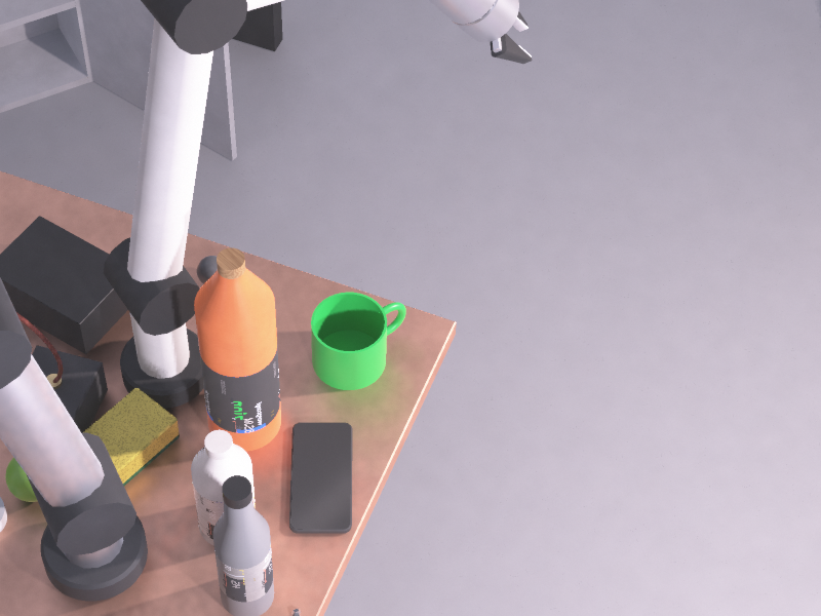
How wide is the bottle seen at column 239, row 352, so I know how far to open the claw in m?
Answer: 0.08
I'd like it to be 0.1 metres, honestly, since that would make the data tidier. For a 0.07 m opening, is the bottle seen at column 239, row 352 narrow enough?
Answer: no
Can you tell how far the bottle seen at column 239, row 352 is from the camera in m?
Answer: 1.85
